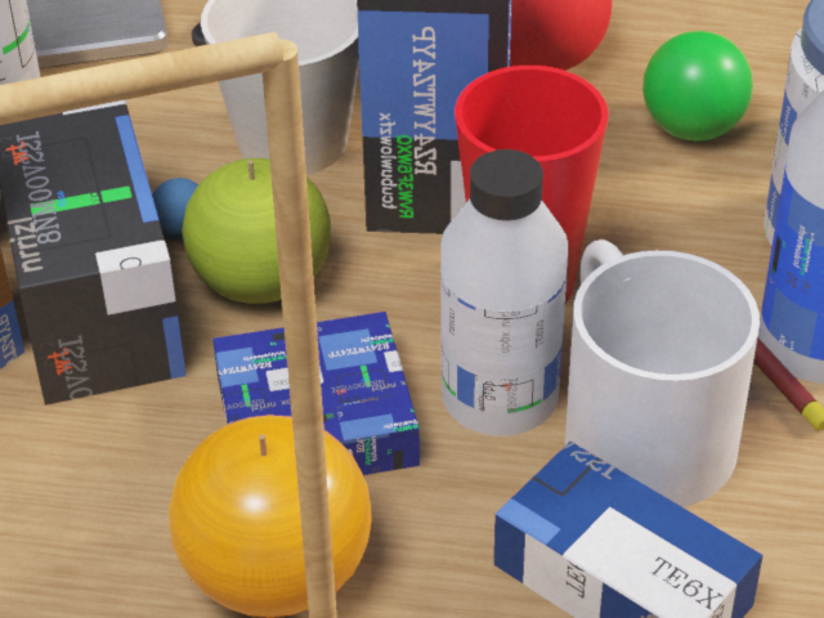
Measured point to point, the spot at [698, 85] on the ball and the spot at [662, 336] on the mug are 16.9 cm apart.
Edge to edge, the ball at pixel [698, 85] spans 5.5 cm.
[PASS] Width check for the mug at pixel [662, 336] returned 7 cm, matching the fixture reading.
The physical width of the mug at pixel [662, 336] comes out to 7 cm.
